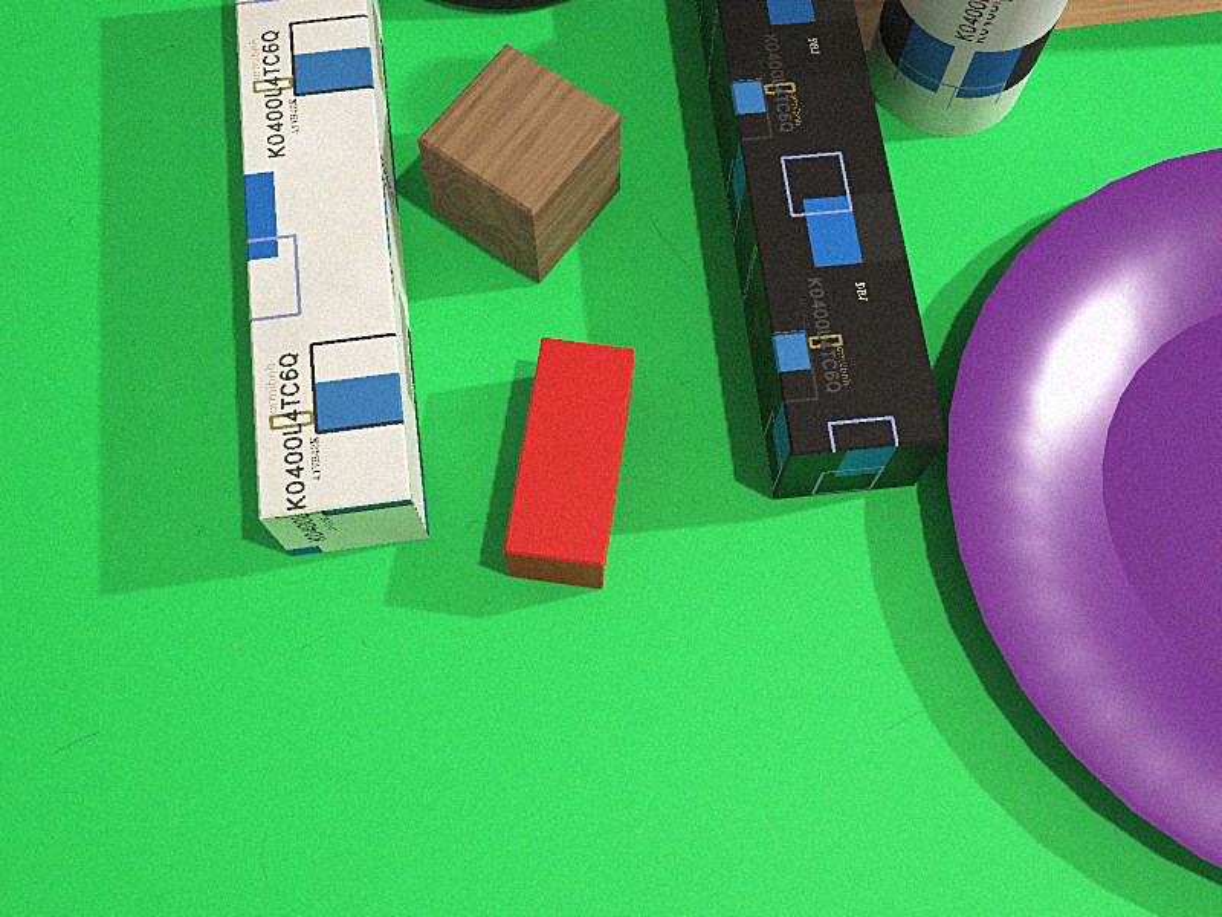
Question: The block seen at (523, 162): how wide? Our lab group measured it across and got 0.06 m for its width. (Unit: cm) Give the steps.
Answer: Real size = 6.0 cm (from the question)
Answer: 6.0 cm
